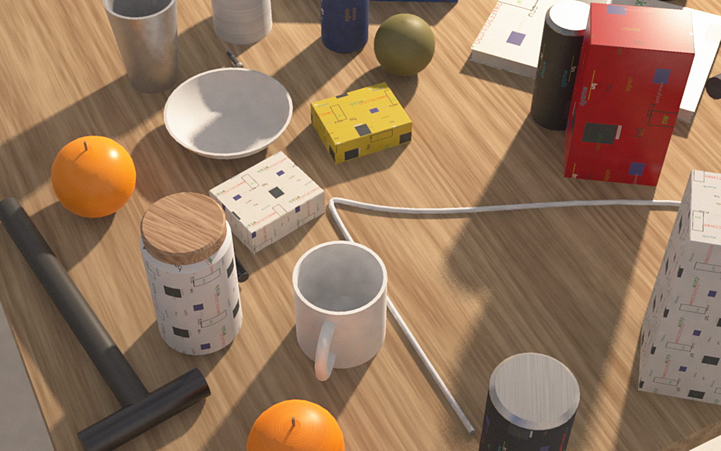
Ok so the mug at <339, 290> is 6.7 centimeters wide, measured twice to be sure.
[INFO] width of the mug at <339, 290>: 6.7 centimeters.
